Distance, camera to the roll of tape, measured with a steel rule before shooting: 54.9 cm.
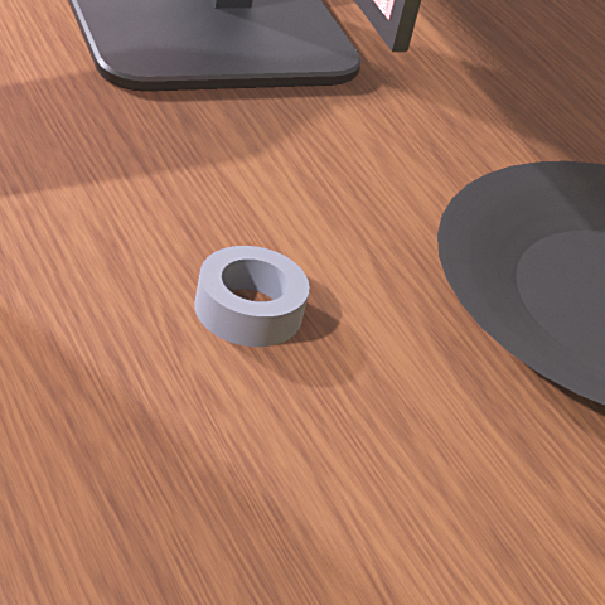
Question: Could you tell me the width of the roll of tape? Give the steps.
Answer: Distance ≈ 54.9 cm (as stated)
Opposite edges: (198, 285), (305, 307)
Size in pixels = √((305 - 198)² + (307 - 285)²) = 109 px
Focal length ≈ 1300 px
Actual size = distance · size in pixels / focal length = 54.9 · 109 / 1300 = 4.6 cm
